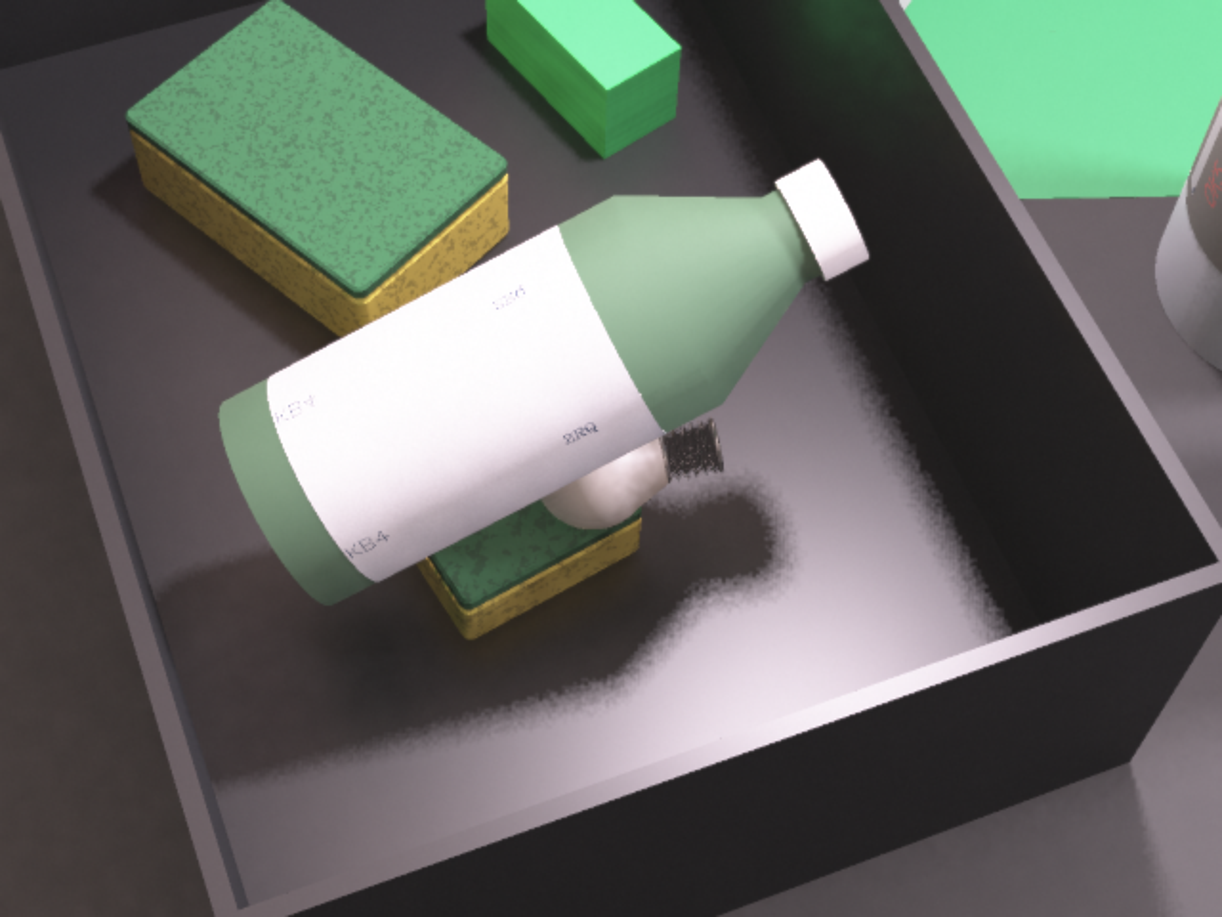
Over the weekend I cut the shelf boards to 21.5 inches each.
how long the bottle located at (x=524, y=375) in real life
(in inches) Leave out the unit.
6.9

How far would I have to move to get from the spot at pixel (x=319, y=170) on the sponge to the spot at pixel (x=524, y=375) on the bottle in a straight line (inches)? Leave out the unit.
6.5

